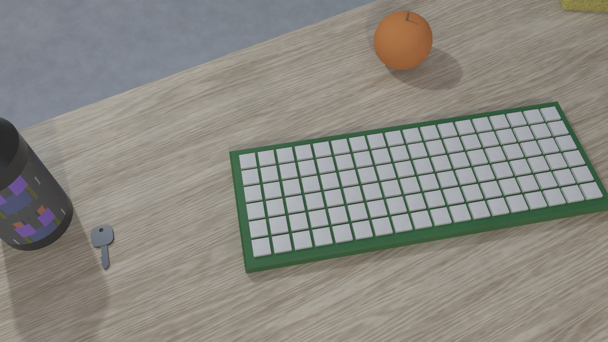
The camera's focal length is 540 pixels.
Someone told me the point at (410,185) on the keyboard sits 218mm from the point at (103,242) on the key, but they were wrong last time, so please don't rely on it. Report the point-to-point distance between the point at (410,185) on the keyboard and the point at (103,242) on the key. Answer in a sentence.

From the point at (410,185) on the keyboard to the point at (103,242) on the key it is 299mm.

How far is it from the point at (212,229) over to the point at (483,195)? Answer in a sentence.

Measured in 3D, the distance from the point at (212,229) to the point at (483,195) is 264mm.

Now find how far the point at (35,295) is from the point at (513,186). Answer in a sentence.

A straight line from the point at (513,186) to the point at (35,295) would be 458mm long.

